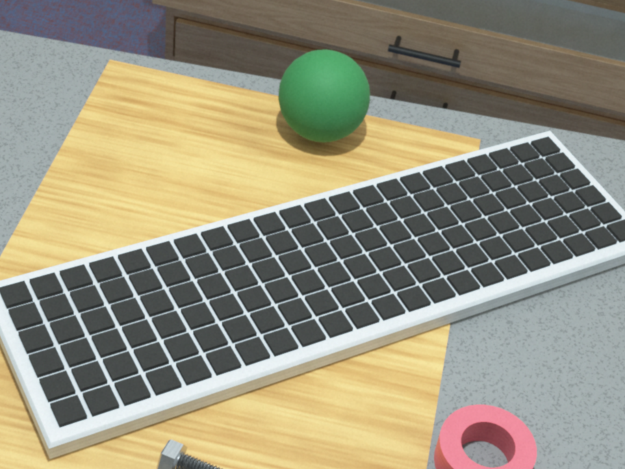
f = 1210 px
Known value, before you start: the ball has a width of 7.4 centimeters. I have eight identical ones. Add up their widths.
That would be 59.2 centimeters.
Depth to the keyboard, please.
That's 87.9 centimeters.
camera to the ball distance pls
97 centimeters from the camera.
